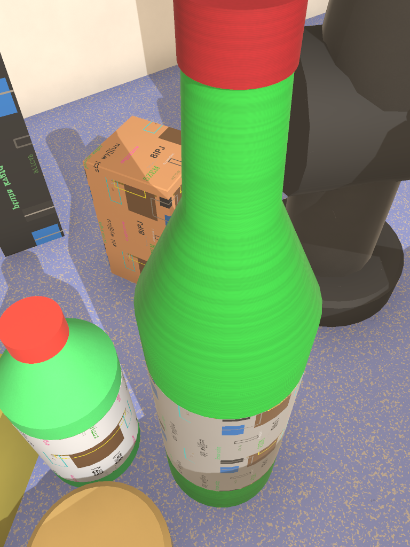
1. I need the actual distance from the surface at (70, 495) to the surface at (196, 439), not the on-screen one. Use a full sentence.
From the surface at (70, 495) to the surface at (196, 439) it is 0.115 m.
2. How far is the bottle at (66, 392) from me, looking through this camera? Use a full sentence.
The range from the camera to the bottle at (66, 392) is 0.236 m.
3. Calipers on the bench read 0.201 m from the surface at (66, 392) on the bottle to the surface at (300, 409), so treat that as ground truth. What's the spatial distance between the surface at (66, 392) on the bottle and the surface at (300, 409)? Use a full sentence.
Measured point to point, the surface at (66, 392) on the bottle and the surface at (300, 409) are 0.201 m apart.
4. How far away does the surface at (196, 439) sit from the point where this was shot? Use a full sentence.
The camera is separated from the surface at (196, 439) by 0.237 m.
